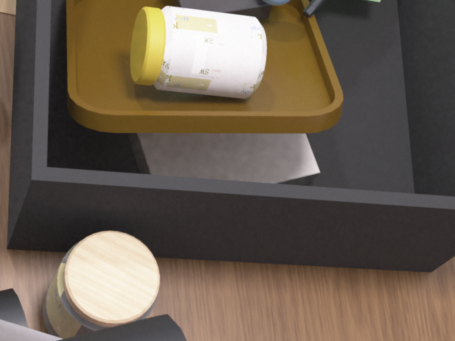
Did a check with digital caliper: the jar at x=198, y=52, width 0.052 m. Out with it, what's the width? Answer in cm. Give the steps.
Physical span = 5.2 cm, as given
No estimate is needed, so the answer is 5.2 cm.
